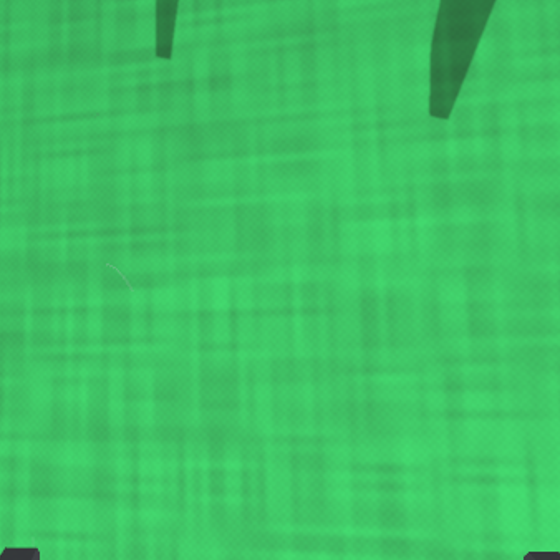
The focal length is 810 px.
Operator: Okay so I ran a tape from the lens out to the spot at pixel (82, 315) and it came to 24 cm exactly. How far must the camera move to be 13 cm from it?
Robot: 11 cm
